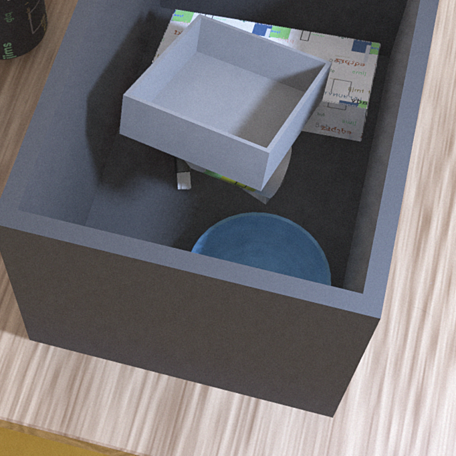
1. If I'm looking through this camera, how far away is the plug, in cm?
94.4cm
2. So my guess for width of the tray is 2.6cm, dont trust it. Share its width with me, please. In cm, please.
12.8cm
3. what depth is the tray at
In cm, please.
85.4cm
